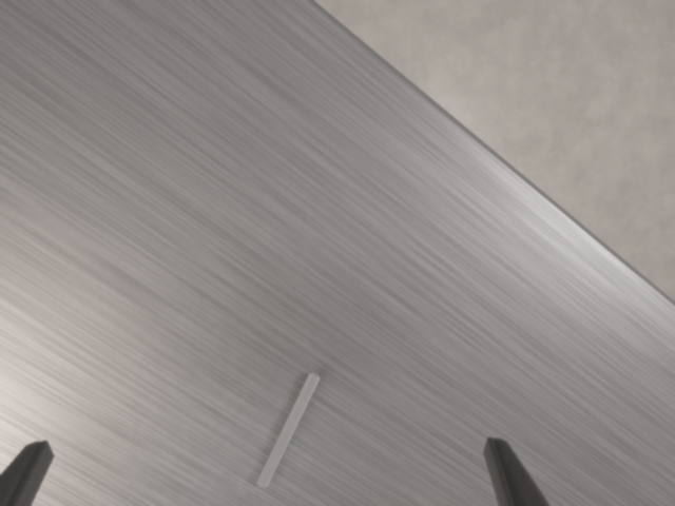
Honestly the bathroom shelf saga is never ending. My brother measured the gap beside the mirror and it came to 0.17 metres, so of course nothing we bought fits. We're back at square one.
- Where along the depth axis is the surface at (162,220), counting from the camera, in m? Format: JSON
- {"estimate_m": 0.175}
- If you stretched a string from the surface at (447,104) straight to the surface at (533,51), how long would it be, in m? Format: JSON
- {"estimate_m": 0.21}
